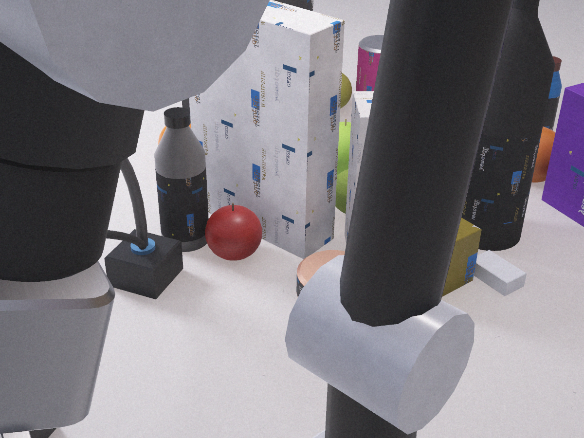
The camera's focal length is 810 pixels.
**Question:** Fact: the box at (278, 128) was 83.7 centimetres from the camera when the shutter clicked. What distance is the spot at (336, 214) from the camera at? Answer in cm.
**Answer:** 97.6 centimetres.

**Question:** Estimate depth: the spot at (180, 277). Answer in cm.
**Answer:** It's 86.8 centimetres away.

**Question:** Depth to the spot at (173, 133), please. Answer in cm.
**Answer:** 84.4 centimetres.

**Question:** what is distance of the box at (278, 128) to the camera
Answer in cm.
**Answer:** Using the given value, 83.7 centimetres.

